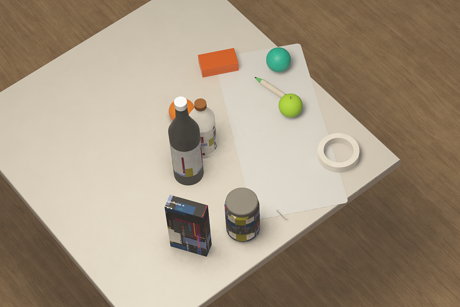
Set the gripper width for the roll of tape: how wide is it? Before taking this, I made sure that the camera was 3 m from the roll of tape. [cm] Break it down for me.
Distance from the camera: about 300.0 cm, as given
Opposite edges: (317, 152), (359, 152)
Apparent size = 359 - 317 = 42 px
Focal length: about 1190 px
Real size = distance from the camera * apparent size / focal length = 300.0 * 42 / 1190 = 10.6 cm
